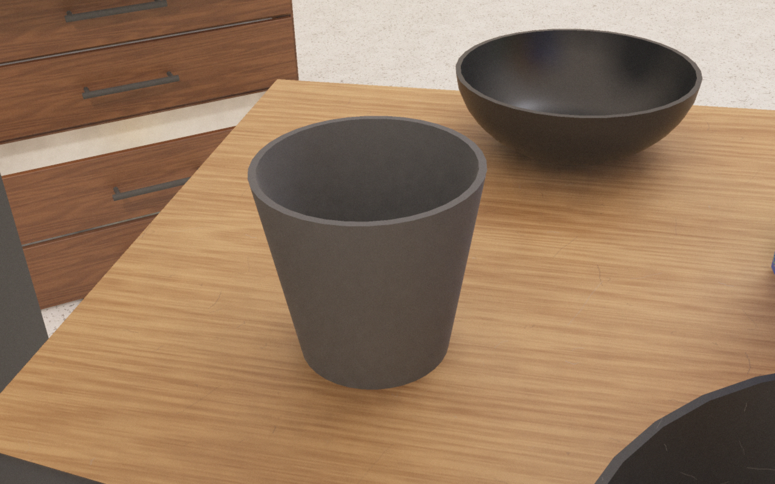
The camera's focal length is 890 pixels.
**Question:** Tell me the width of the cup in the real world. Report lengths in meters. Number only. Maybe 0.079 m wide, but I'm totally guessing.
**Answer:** 0.078

